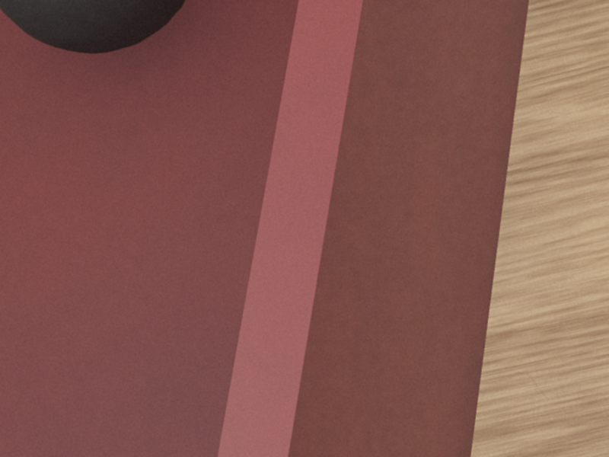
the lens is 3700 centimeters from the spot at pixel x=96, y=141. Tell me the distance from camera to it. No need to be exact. About 52 centimeters, going by the photo. Is 3700 centimeters a typo?
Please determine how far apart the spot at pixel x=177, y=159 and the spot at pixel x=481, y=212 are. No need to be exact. Roughly 10 centimeters
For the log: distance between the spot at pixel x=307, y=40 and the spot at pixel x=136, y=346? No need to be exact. Roughly 19 centimeters
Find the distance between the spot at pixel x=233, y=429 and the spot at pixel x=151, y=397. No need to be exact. Roughly 19 centimeters
